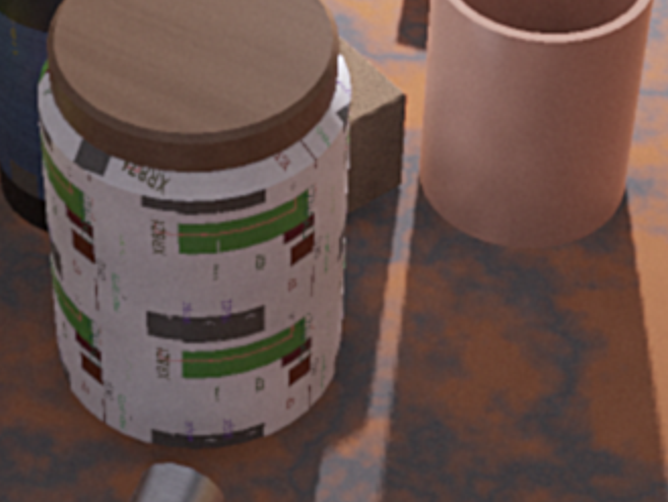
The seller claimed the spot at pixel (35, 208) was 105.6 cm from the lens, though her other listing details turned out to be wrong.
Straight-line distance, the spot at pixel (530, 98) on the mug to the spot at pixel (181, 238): 14.1 cm.
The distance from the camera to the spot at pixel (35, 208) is 81.6 cm.
